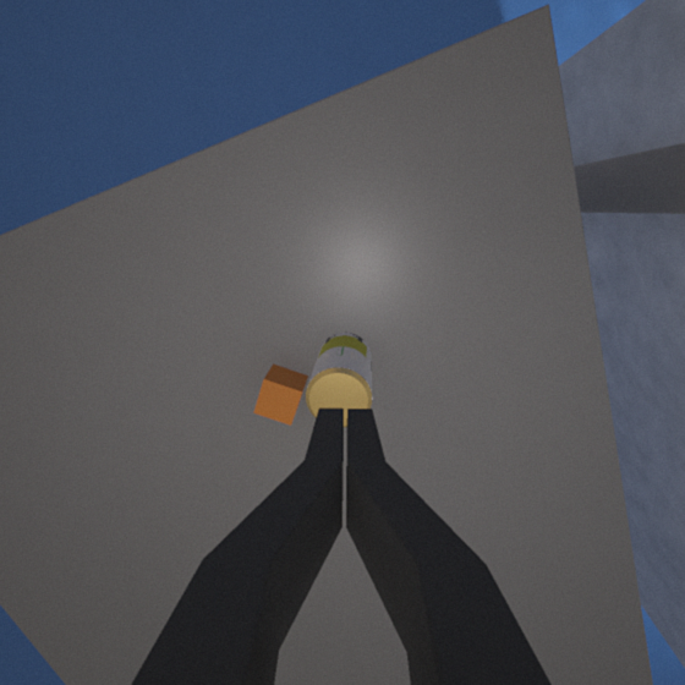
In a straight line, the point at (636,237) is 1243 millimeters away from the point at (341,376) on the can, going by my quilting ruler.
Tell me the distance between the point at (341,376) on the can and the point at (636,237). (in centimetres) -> 124.3
